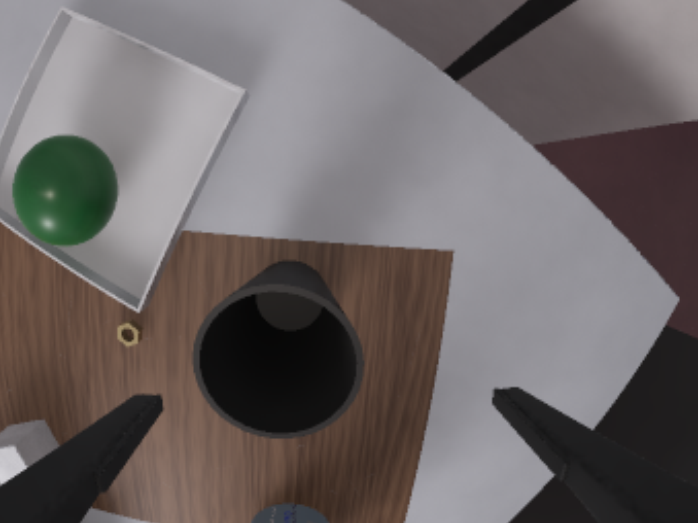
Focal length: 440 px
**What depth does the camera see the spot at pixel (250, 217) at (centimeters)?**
27.6

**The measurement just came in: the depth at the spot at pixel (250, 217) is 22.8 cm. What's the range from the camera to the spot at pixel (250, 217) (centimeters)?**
22.8

